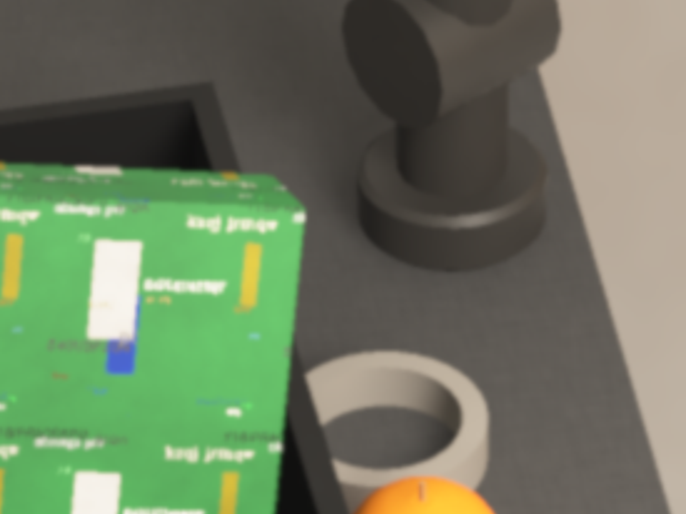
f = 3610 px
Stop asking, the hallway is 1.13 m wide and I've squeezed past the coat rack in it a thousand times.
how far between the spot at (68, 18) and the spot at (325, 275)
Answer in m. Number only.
0.28
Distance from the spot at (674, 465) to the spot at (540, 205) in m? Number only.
0.96
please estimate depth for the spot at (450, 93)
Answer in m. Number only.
1.77
